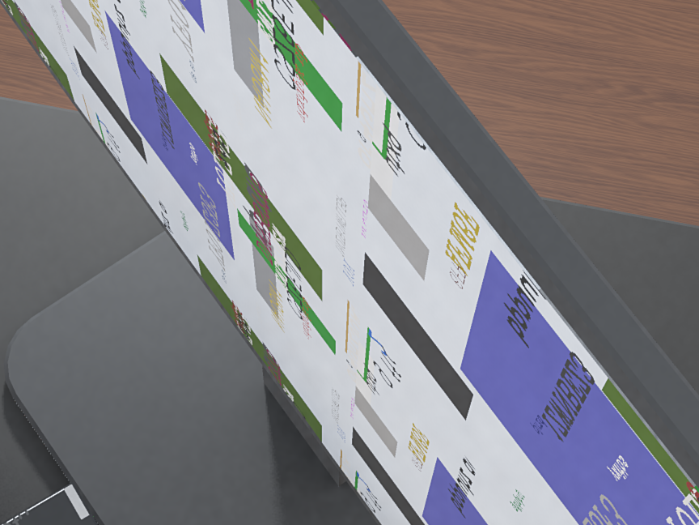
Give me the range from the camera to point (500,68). 178.7 cm
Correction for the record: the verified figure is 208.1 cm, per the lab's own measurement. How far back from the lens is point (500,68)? 208.1 cm
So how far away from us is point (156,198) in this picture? 77.8 cm
